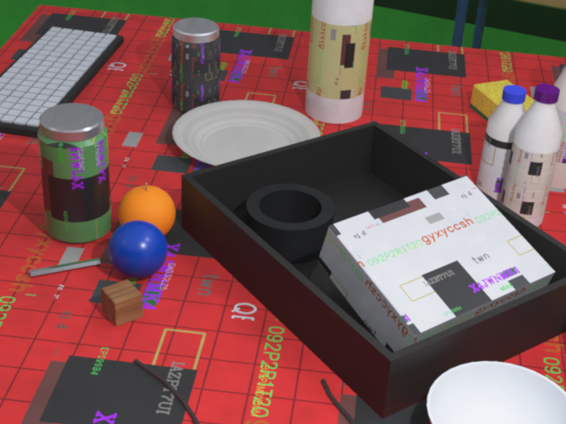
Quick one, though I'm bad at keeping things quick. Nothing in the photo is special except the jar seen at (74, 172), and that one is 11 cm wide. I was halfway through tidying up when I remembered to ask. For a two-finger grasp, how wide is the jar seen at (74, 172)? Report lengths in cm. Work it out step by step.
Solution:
True span ≈ 11.0 cm (your figure)
Answer: 11.0 cm
